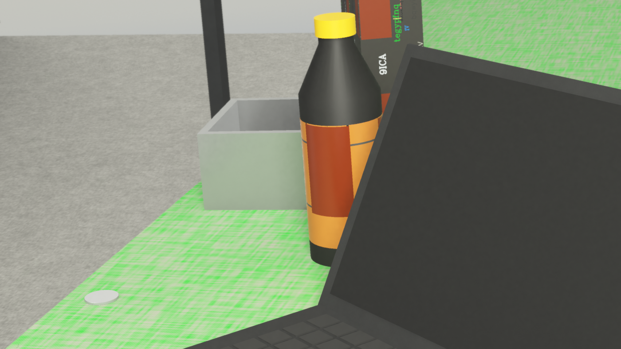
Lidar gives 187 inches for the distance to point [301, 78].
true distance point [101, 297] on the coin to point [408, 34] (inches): 15
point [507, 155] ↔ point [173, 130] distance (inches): 137
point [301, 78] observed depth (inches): 187
